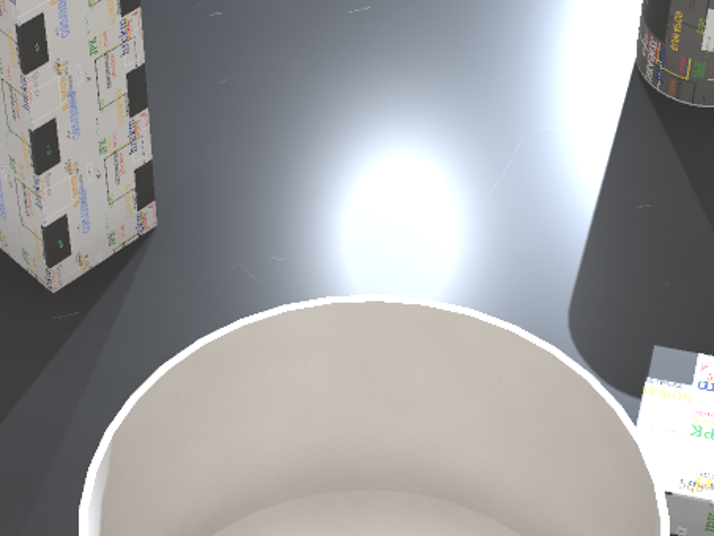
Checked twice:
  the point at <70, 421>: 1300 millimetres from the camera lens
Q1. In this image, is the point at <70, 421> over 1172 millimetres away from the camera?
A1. yes

